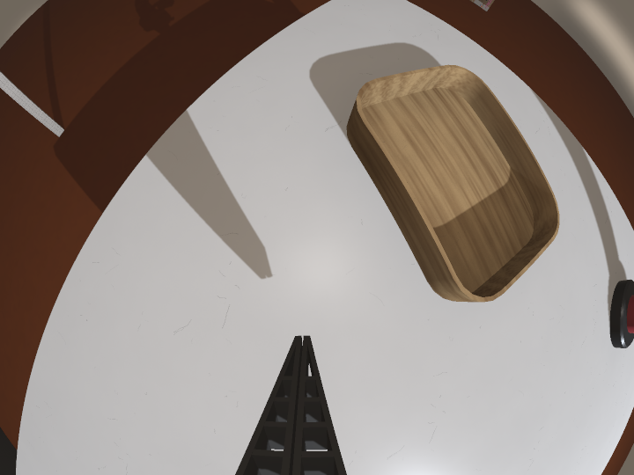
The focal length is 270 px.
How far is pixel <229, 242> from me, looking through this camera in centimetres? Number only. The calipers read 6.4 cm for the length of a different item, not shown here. 15.2
